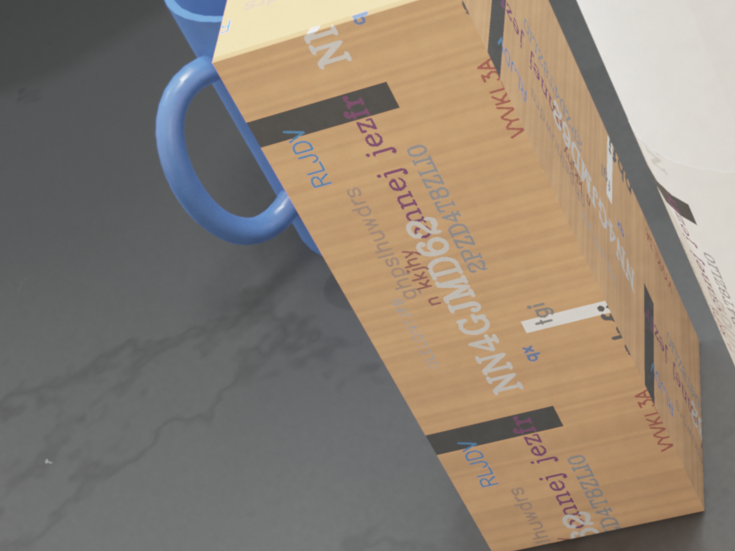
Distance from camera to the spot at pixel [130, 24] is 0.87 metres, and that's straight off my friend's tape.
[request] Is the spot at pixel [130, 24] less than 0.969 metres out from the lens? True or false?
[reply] True
